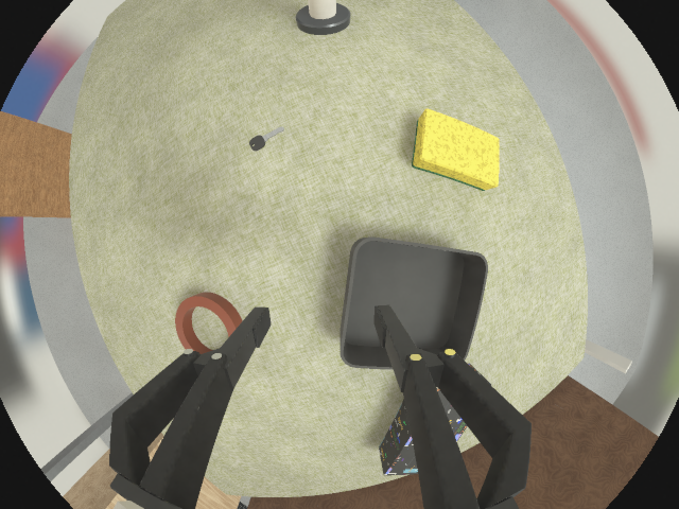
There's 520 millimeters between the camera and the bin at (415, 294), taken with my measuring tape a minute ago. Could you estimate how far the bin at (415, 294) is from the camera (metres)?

0.52 m

